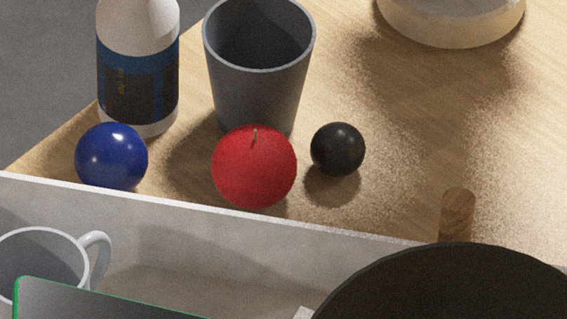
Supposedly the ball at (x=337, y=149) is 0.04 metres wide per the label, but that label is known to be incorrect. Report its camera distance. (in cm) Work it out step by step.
Real size ~ 4.2 cm
Endpoints: (309, 149), (365, 149)
Apparent size = 365 - 309 = 56 px
Focal length ~ 2900 px
Distance = focal length * real size / apparent size = 2900 * 4.2 / 56 = 217.5 cm
